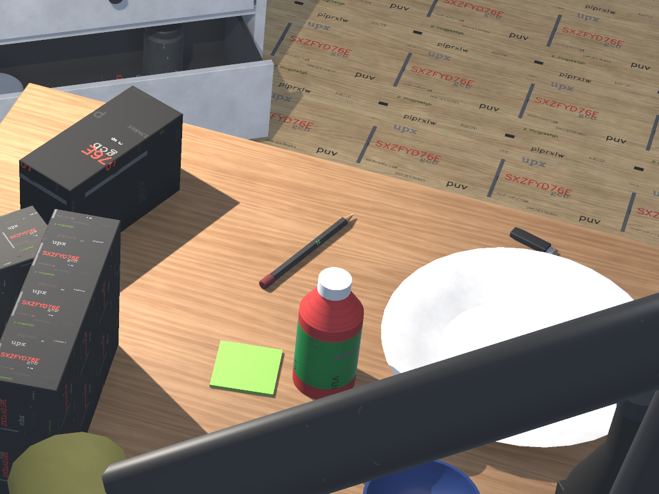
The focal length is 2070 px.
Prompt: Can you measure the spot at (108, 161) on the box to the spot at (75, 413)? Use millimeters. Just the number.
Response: 302

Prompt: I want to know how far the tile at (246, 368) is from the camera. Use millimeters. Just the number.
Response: 1921

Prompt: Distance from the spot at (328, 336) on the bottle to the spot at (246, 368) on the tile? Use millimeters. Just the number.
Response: 111

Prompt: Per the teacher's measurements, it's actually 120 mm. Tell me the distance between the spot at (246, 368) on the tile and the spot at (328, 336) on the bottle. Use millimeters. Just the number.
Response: 120

